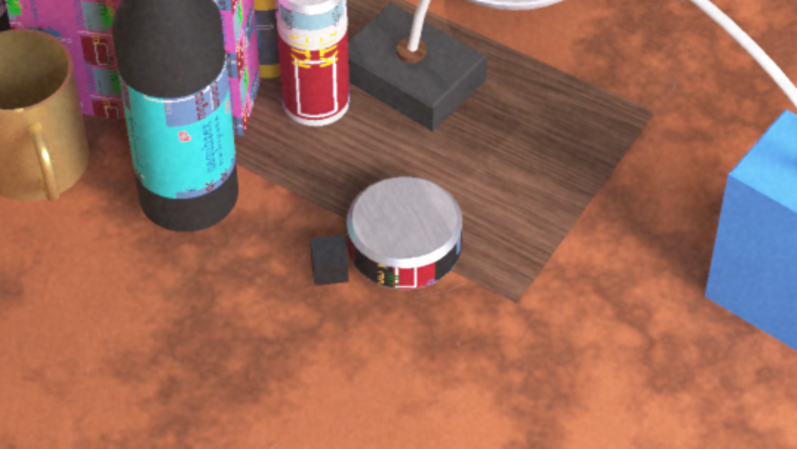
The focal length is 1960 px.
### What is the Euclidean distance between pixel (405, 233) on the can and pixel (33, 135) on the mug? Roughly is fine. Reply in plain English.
About 28cm apart.

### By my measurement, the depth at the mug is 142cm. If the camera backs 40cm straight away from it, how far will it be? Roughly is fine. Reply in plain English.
Going by the figure you gave, it's 182cm.

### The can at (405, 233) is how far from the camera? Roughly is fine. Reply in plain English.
The camera is 143cm from the can at (405, 233).

